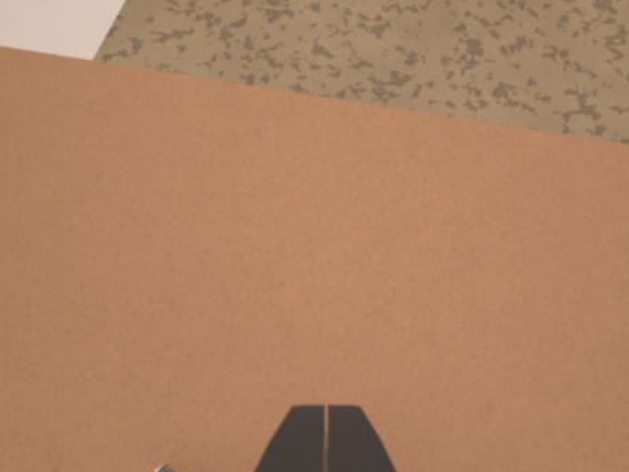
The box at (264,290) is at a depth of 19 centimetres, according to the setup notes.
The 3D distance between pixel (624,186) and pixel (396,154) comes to 8.8 centimetres.
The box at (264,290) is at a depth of 19 centimetres.
